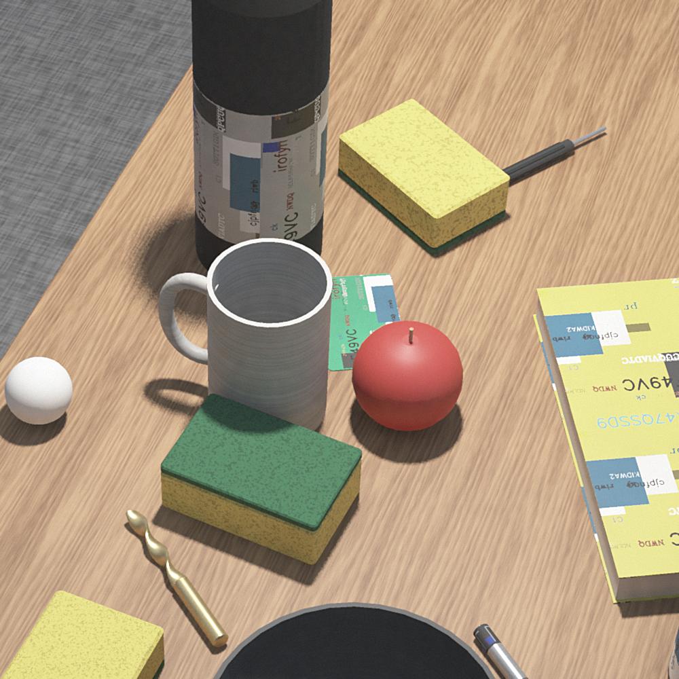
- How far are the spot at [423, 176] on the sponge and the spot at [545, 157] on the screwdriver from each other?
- around 11 centimetres
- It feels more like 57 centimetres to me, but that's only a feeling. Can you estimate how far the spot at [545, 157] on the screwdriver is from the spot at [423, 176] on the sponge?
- around 11 centimetres
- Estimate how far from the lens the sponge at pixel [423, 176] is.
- around 149 centimetres
